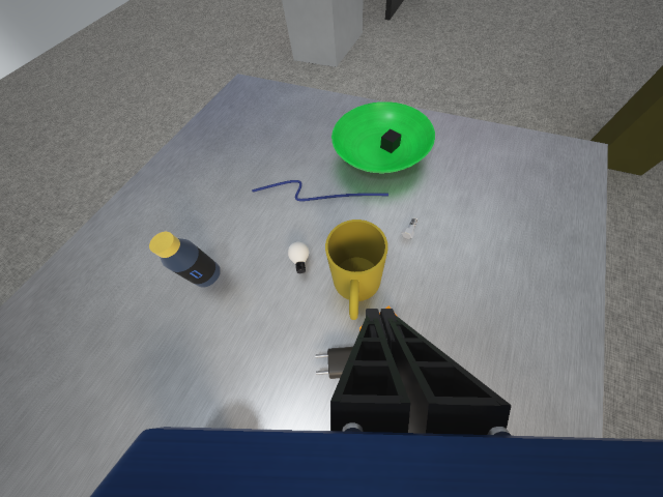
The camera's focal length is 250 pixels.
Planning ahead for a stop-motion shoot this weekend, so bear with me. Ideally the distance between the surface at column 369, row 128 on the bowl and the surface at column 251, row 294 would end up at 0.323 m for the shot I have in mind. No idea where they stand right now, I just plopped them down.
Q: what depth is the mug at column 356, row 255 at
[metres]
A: Approximately 0.379 m.
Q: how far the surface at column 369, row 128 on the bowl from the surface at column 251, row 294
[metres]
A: Just about 0.388 m.
